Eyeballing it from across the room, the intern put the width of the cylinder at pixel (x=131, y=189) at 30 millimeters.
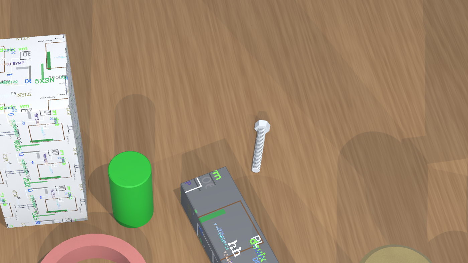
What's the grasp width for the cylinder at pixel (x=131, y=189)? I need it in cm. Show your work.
Depth ≈ 86.9 cm
Edge pixels: (110, 190), (152, 188)
Size in the image = √((152 - 110)² + (190 - 188)²) = 42 px
Focal length ≈ 1020 px
True size = depth × size in the image / focal length = 86.9 × 42 / 1020 = 3.6 cm
